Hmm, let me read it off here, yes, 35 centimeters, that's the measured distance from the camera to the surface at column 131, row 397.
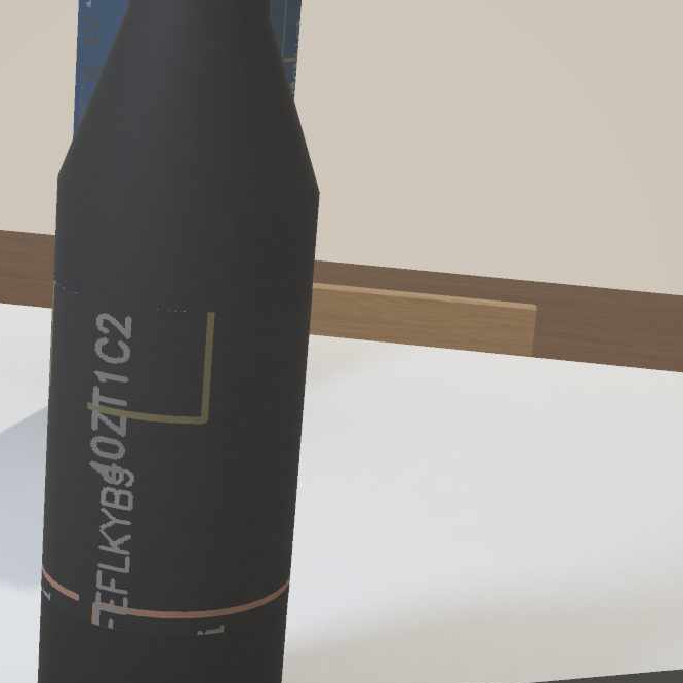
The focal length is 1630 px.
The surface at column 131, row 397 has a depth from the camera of 35 centimeters.
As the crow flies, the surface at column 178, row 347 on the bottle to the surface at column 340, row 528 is 22.5 centimeters.
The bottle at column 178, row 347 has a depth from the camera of 34.6 centimeters.
